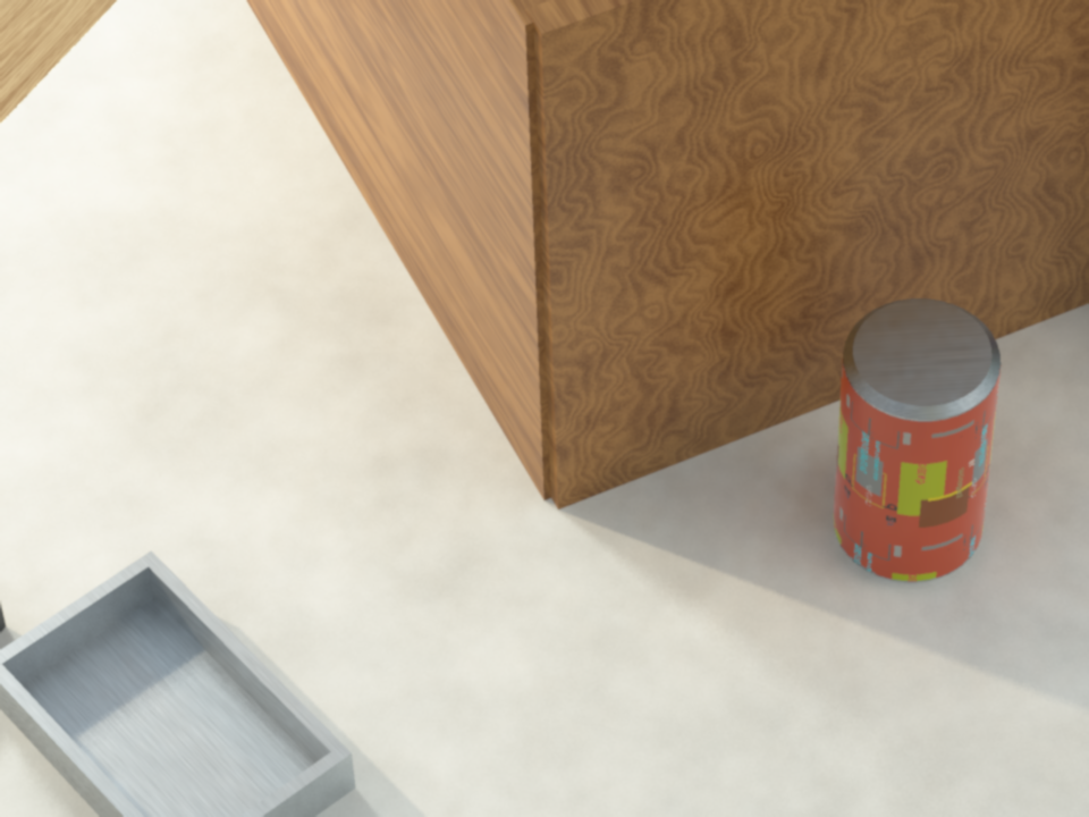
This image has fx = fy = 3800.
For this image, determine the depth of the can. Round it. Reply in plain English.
Approximately 158 centimeters.
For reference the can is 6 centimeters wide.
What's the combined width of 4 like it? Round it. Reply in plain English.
Going by the figure you gave, it's 24 centimeters.
